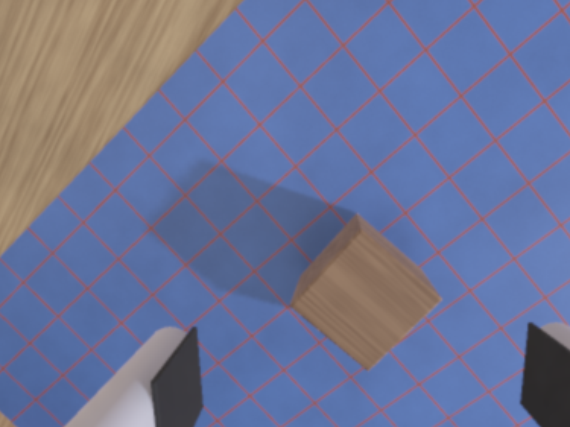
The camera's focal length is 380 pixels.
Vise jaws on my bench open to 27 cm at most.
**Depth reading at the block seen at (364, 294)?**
Depth: 16.1 cm.

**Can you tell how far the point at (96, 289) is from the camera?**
Maybe 23.4 cm.

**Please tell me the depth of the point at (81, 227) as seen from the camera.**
I'd say 22.9 cm.

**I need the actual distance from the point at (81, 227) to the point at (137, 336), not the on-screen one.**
Roughly 7.2 cm.

